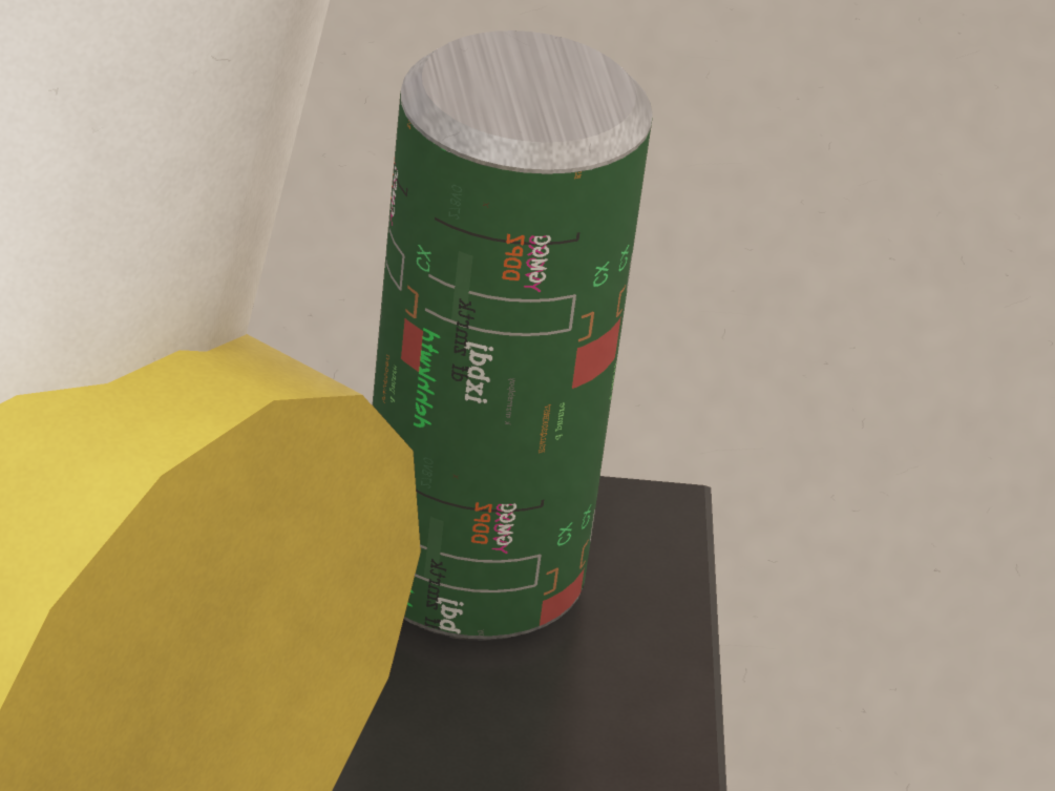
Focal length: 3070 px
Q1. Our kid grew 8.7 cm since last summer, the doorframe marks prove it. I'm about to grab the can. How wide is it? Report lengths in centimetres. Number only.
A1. 5.2

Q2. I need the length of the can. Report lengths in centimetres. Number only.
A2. 13.9

